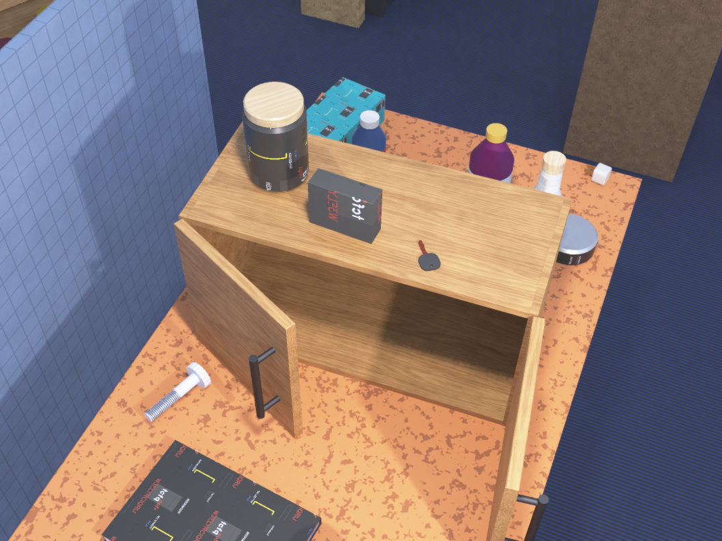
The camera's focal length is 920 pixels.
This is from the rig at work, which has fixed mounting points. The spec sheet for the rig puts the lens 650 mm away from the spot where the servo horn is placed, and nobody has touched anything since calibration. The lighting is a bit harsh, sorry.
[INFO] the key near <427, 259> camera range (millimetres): 1111
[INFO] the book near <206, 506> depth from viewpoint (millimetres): 1147
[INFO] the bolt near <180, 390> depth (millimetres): 1248
